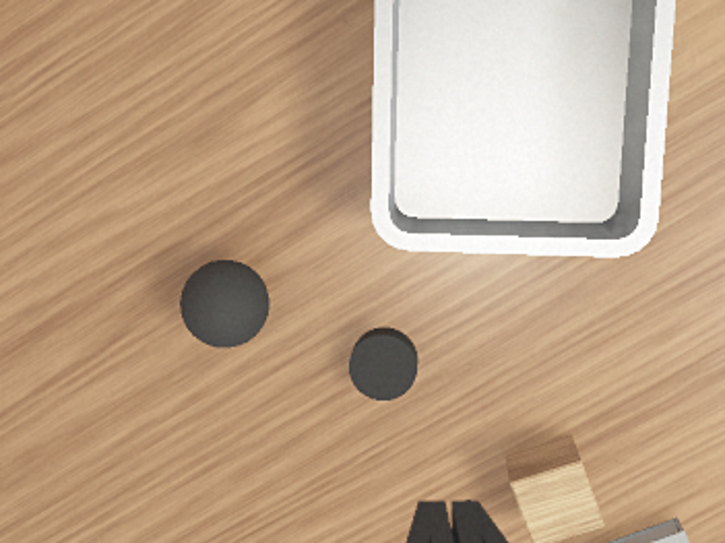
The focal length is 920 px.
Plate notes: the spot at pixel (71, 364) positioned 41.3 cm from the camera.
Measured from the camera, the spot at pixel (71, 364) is 41.3 cm away.
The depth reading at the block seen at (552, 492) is 37.3 cm.
